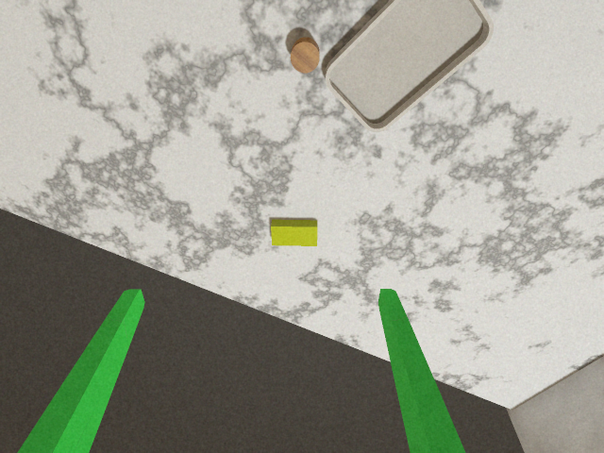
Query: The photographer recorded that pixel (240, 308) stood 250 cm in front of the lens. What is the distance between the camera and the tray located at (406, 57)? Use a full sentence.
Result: The tray located at (406, 57) is at a depth of 48.9 cm.
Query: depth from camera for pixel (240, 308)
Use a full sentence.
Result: The distance from the camera to pixel (240, 308) is 250 cm.
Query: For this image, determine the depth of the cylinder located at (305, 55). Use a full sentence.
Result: The cylinder located at (305, 55) has a depth from the camera of 46.5 cm.
